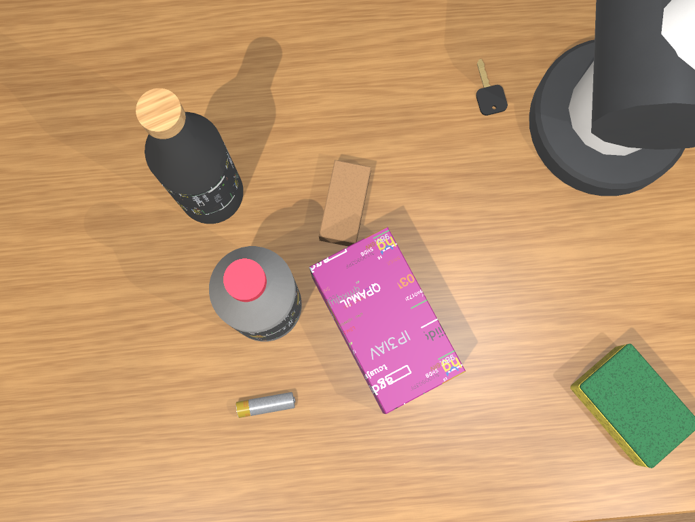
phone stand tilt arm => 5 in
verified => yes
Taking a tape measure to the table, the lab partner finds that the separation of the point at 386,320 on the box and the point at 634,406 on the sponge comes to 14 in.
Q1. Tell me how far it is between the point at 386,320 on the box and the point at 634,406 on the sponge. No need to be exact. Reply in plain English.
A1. Going straight from the point at 386,320 on the box to the point at 634,406 on the sponge covers 14 in.

